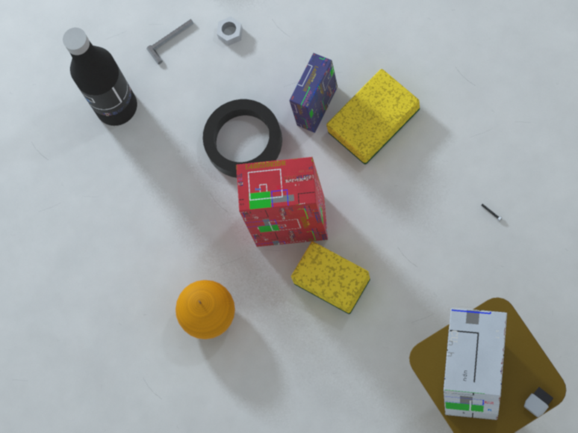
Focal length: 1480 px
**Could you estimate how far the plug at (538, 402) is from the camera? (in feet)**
5.7

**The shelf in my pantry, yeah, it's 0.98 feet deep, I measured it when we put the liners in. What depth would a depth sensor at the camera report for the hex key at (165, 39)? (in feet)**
6.8

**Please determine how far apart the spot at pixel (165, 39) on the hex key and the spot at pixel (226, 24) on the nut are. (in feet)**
0.3

